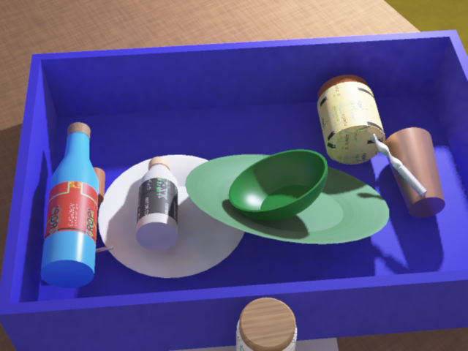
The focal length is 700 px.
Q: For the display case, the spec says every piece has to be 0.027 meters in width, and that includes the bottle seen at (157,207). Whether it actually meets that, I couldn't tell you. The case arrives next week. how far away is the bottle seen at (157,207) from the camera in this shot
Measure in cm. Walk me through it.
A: Physical size: about 4.9 cm
Edges: (138, 203), (177, 203)
Apparent size = 177 - 138 = 39 px
Distance from the camera = focal length * physical size / apparent size = 700 * 4.9 / 39 = 87.9 cm
